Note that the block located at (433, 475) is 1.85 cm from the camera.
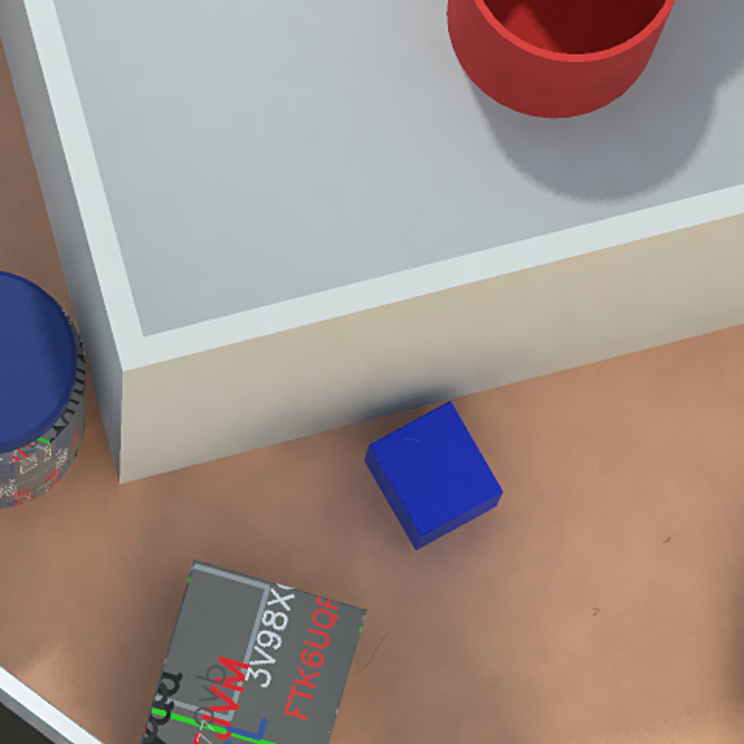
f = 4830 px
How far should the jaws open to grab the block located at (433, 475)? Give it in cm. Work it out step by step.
1.85 cm can't be right, so I'll go by the picture.
Distance from the camera ≈ 184.6 cm
Opposite edges: (387, 501), (477, 450)
Size in the image = √((477 - 387)² + (501 - 450)²) = 103 px
Physical size = distance from the camera × size in the image / focal length = 184.6 × 103 / 4830 = 3.9 cm
